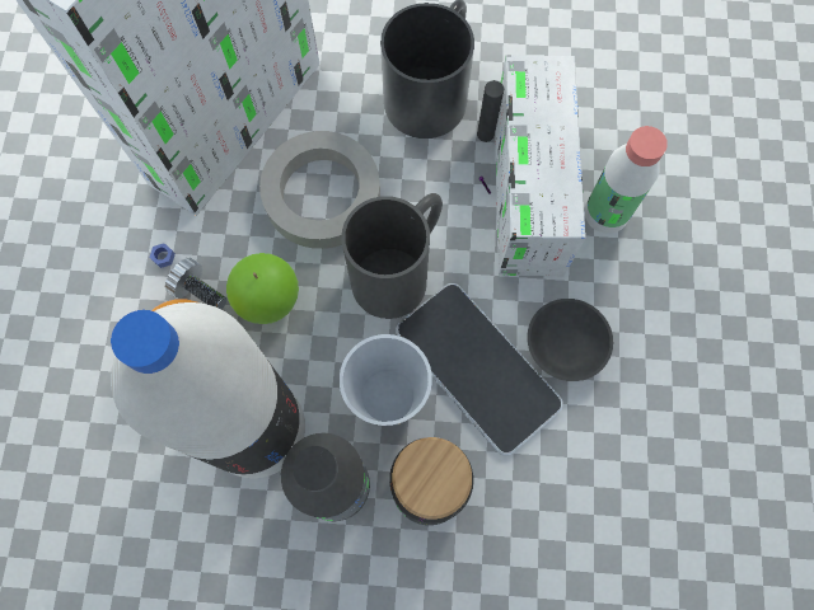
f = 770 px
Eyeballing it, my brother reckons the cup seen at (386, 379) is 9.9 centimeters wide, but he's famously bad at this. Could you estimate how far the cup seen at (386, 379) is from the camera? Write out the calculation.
True size ≈ 7.5 cm
Edges: (340, 379), (431, 379)
Apparent size = 431 − 340 = 91 px
Distance = focal length × true size ÷ apparent size = 770 × 7.5 ÷ 91 = 63.5 cm
